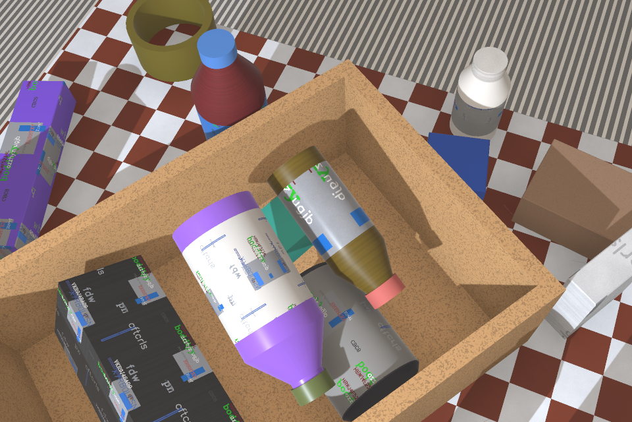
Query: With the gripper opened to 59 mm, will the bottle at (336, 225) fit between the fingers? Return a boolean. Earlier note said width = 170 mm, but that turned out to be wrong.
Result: true
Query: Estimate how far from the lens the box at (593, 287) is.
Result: 508 mm
